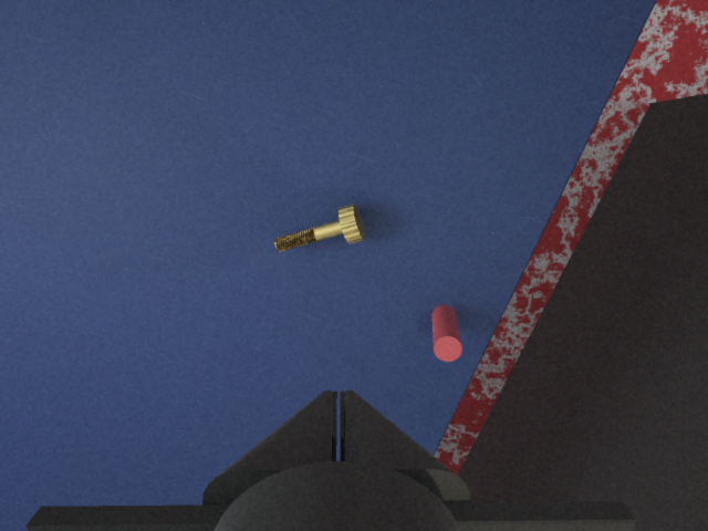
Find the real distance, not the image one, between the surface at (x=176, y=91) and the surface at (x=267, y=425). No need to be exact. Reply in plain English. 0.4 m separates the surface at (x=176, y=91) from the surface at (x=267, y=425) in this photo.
Straight line: 0.4 m.
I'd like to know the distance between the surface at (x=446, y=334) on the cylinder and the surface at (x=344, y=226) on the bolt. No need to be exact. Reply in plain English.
0.14 m
